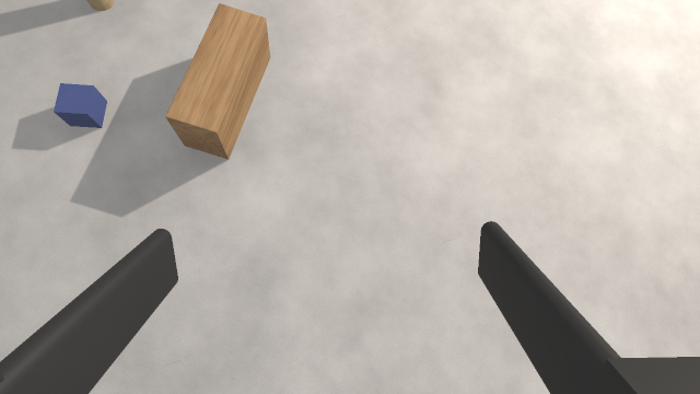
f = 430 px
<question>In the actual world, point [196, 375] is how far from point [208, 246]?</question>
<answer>86 mm</answer>
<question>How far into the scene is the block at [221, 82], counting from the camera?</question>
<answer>290 mm</answer>
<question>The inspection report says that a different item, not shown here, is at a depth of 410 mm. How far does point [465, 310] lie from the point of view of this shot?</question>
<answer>313 mm</answer>
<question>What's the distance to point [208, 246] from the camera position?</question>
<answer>306 mm</answer>
